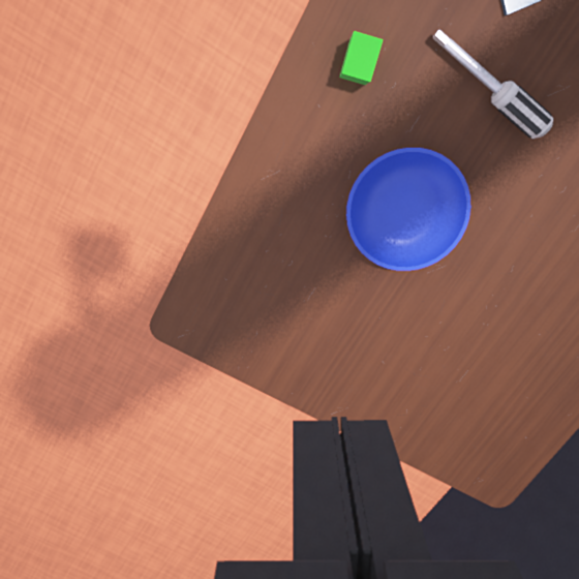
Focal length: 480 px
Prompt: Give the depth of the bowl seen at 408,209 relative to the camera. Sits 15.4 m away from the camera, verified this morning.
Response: Roughly 15.4 in. The 15.4 m figure must have the wrong number or unit.

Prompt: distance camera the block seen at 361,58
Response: 13.1 in

